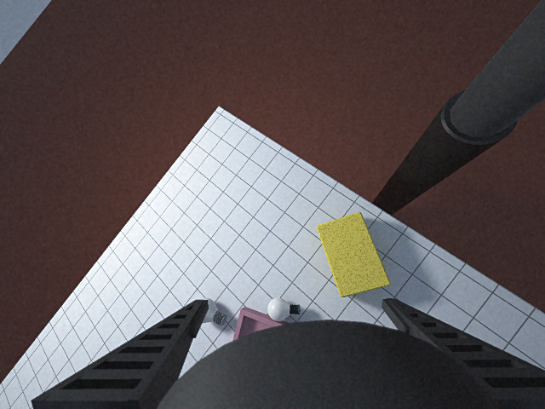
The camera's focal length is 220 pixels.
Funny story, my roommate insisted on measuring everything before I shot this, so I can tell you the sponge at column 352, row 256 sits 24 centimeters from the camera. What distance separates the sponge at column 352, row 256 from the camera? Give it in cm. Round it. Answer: 24 centimeters.
